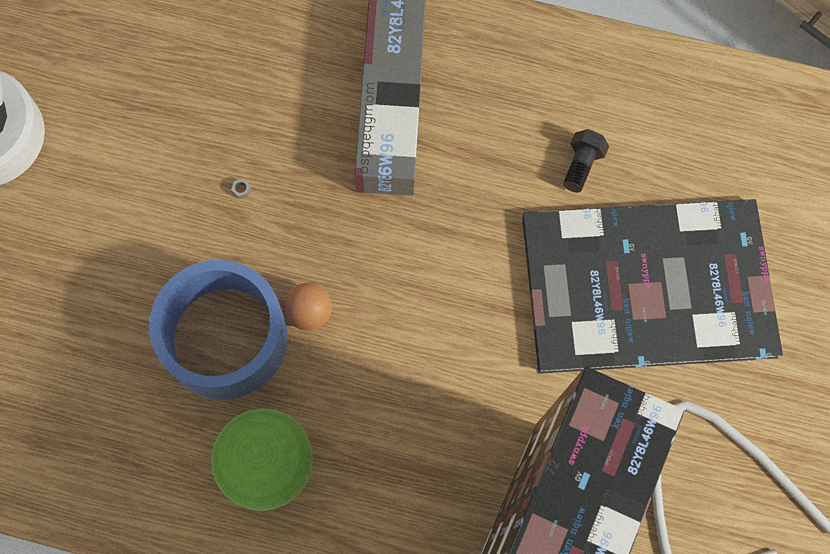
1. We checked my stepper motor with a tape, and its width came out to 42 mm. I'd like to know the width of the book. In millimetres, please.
Around 125 mm.
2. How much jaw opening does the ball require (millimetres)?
Around 34 mm.
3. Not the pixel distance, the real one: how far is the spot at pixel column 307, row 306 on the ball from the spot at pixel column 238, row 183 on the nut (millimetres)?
Around 125 mm.
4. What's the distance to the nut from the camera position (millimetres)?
Around 809 mm.
